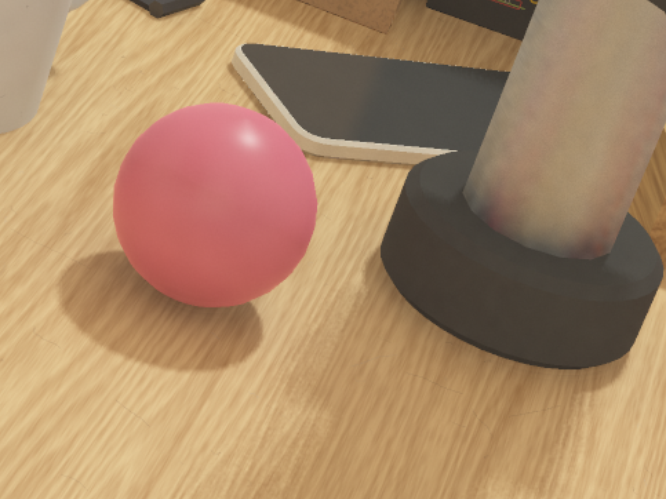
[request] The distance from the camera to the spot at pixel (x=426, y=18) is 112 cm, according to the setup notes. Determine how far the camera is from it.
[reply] 112 cm
